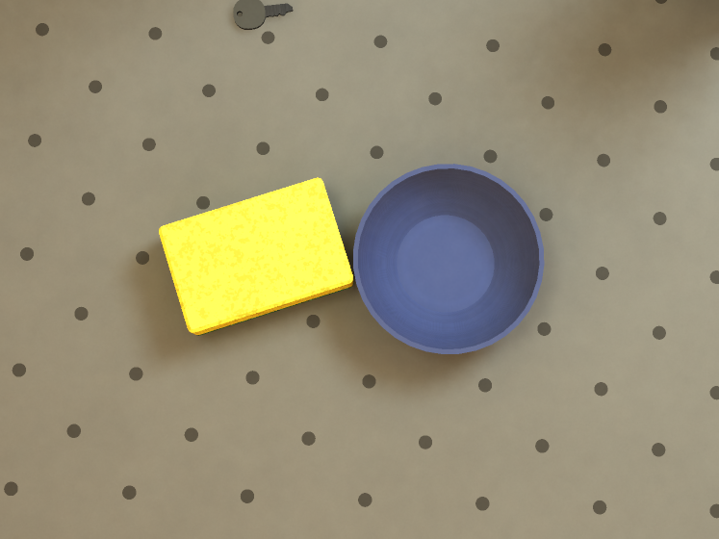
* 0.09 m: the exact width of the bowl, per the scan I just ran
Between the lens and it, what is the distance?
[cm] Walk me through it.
Actual span ≈ 9.0 cm, as given
Endpoints: (353, 258), (543, 258)
Span in the image = 543 - 353 = 190 px
Focal length ≈ 1490 px
Distance = focal length × actual span / span in the image = 1490 × 9.0 / 190 = 70.6 cm
